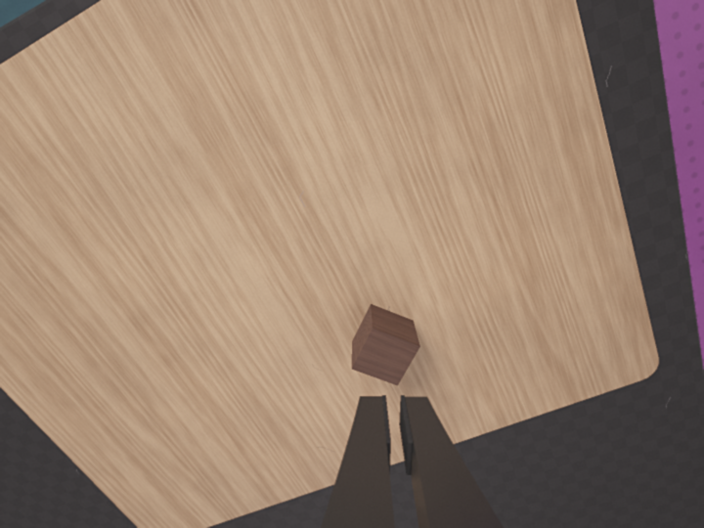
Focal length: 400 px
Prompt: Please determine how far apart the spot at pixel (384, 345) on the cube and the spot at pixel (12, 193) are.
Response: 0.187m.

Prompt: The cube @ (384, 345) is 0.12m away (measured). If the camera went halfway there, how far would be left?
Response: 0.06m.

